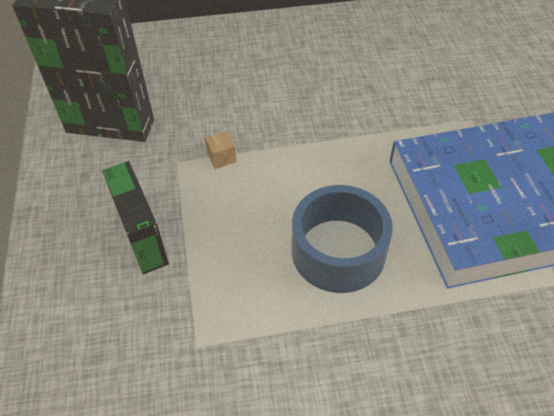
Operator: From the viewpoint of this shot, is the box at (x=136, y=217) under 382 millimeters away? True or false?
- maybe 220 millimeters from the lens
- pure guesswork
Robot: False.
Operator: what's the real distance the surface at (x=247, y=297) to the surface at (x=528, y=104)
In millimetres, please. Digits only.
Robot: 422
